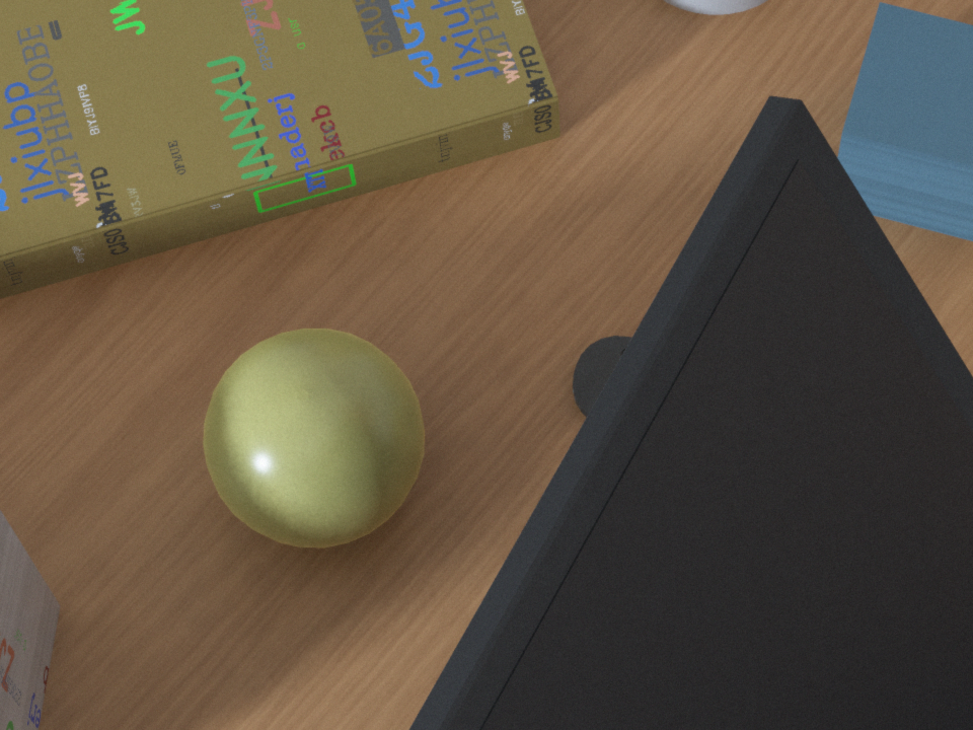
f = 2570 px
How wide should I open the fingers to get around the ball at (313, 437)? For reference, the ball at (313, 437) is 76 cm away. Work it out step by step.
Depth = 76.0 cm (as stated)
Opposite edges: (204, 438), (424, 438)
Apparent span = 424 - 204 = 220 px
True span = depth * apparent span / focal length = 76.0 * 220 / 2570 = 6.5 cm
